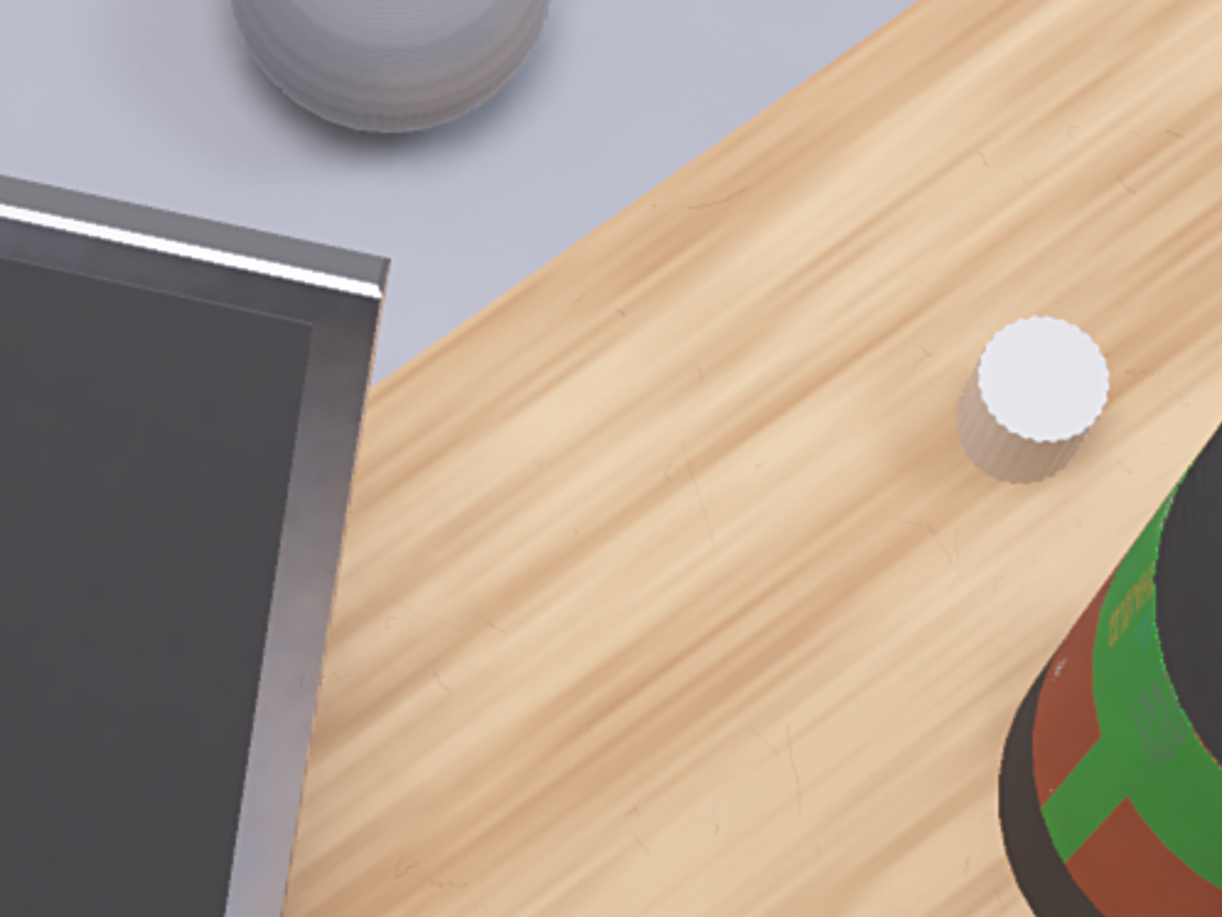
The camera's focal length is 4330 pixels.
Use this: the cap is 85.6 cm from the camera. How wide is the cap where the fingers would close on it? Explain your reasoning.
Depth: about 85.6 cm (given)
Edge pixels: (974, 370), (1089, 431)
Apparent span = sqrt((1089 - 974)^2 + (431 - 370)^2) = 130 px
Physical span = depth * apparent span / focal length = 85.6 * 130 / 4330 = 2.6 cm
